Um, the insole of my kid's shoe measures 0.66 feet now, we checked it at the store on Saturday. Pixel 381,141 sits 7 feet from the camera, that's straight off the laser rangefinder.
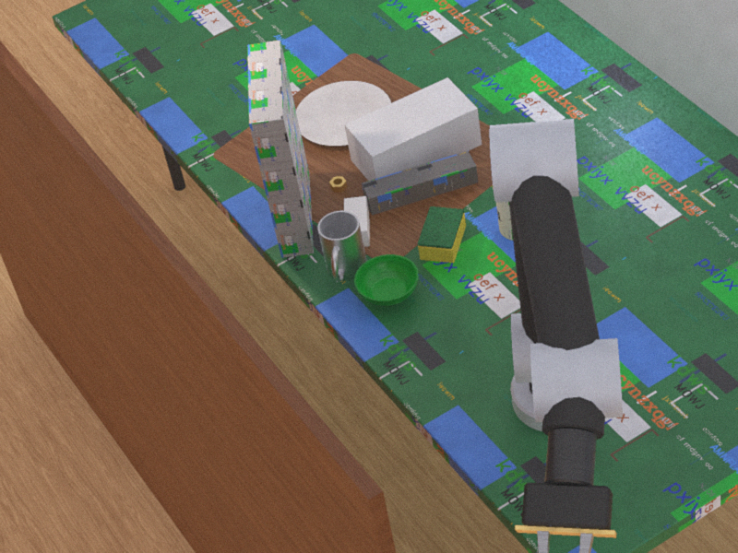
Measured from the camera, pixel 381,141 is 7 feet away.
